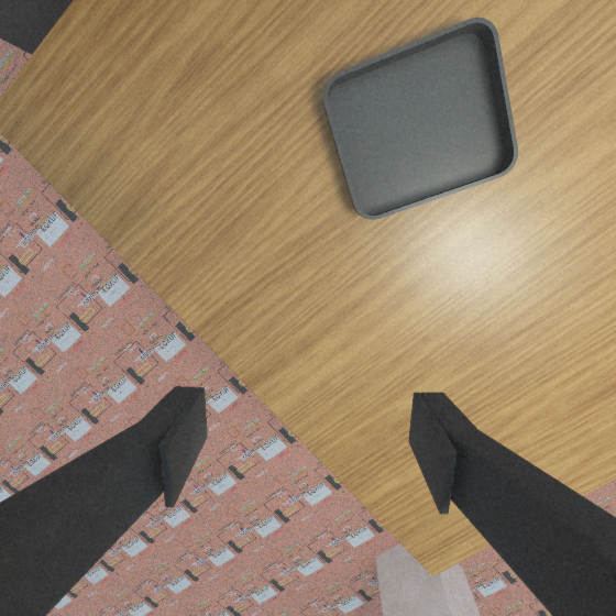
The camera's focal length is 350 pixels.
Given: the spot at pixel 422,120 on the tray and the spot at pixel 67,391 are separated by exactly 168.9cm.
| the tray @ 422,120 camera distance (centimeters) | 37.7 |
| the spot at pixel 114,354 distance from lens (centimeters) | 142.7 |
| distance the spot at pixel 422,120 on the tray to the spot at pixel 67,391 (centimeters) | 168.9 |
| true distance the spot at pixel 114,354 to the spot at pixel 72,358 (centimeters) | 18.7 |
